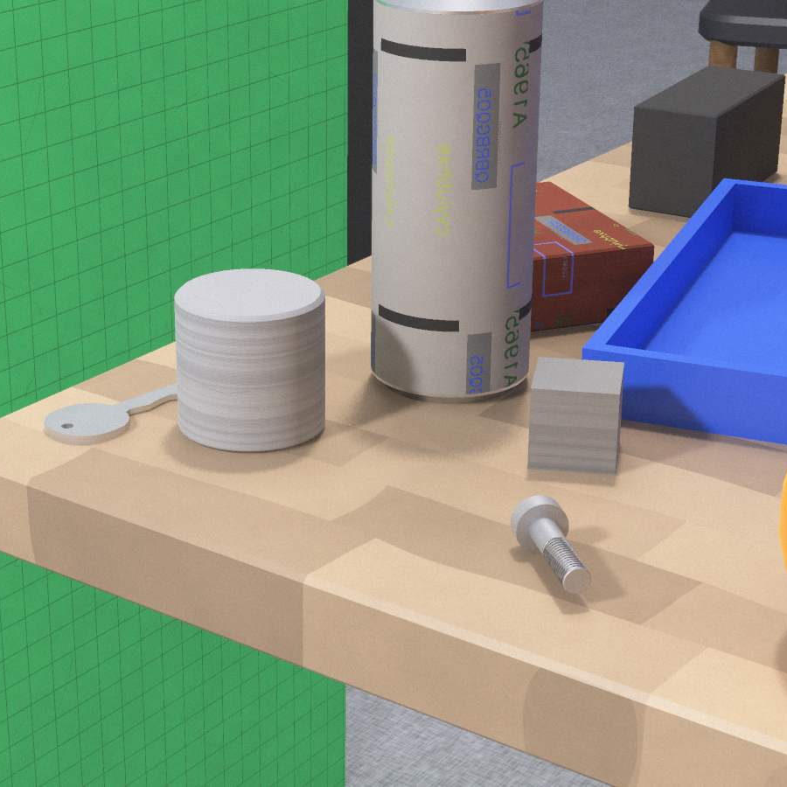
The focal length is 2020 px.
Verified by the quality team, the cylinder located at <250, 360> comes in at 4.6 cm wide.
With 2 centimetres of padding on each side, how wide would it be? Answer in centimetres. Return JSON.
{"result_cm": 8.6}

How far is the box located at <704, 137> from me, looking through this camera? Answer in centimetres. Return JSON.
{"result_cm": 83.3}

